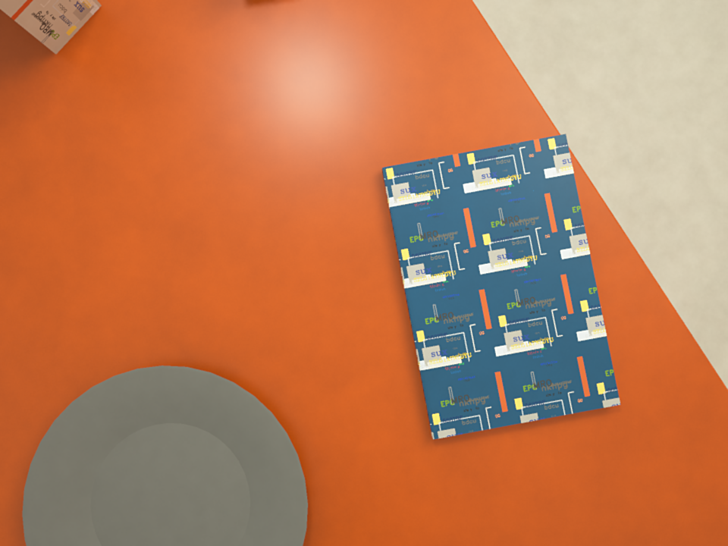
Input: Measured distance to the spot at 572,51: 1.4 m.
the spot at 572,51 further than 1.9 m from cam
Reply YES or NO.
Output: NO.
